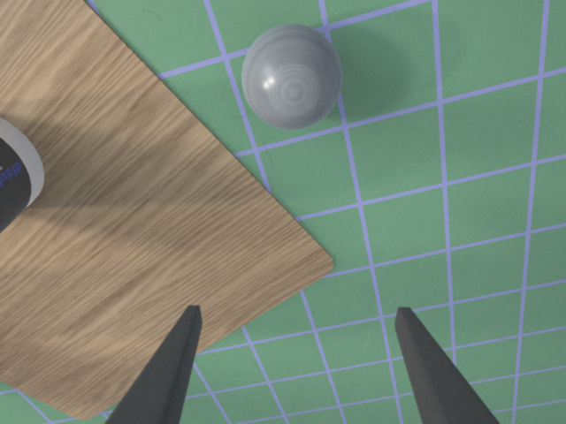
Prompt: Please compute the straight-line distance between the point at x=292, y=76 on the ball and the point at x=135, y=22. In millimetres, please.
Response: 91mm

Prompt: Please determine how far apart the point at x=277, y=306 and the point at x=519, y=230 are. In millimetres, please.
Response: 179mm

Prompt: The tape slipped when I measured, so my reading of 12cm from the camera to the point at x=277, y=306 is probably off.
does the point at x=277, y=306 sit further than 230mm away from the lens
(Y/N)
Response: Y

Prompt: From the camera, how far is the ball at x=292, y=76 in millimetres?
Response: 166mm

